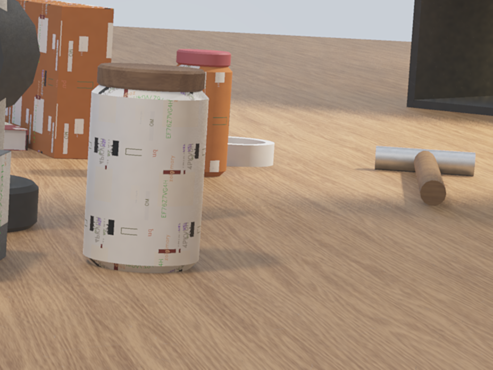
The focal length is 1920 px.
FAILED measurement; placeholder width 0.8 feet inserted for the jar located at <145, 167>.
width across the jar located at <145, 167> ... 0.3 feet
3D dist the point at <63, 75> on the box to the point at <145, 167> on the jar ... 2.4 feet
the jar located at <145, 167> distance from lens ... 4.4 feet
